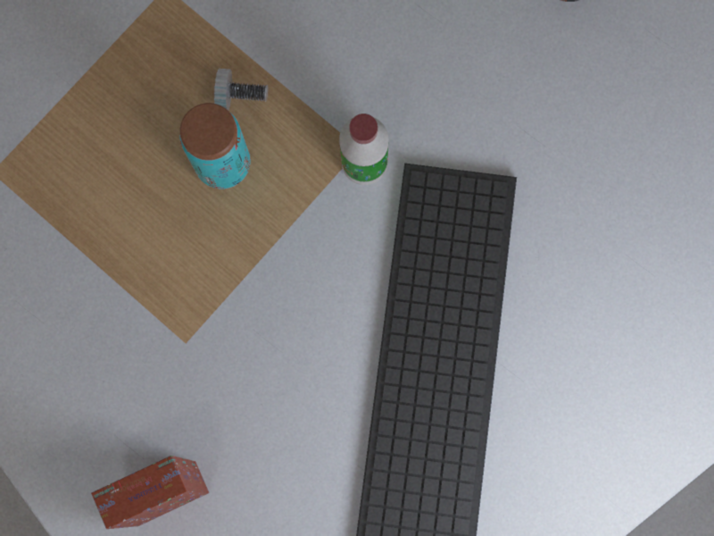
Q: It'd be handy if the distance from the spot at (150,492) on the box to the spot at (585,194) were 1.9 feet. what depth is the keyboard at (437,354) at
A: 4.6 feet.
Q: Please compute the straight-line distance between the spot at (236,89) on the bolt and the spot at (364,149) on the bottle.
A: 0.6 feet.
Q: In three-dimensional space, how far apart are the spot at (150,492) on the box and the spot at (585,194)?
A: 2 feet.
